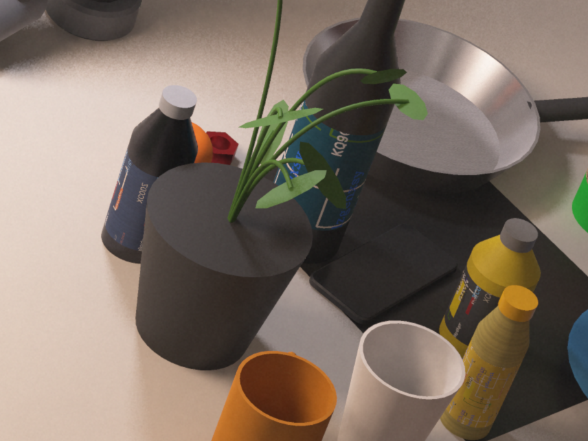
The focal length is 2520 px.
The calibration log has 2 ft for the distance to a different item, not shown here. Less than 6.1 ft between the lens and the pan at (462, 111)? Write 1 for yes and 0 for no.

0

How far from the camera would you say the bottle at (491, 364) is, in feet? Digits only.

6.8

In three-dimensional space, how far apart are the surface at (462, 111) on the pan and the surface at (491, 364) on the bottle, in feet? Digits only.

1.5

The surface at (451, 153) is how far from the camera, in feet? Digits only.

8

